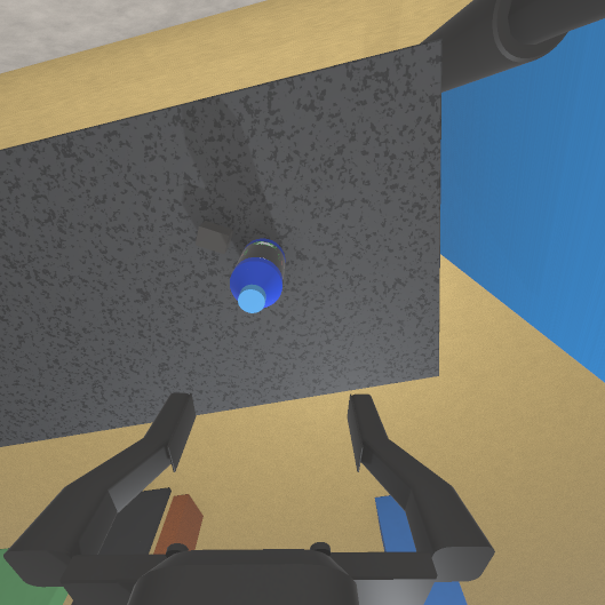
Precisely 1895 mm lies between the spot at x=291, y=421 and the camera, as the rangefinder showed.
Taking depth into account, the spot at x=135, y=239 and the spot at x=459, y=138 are 955 mm apart.
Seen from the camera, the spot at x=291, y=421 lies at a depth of 1895 mm.
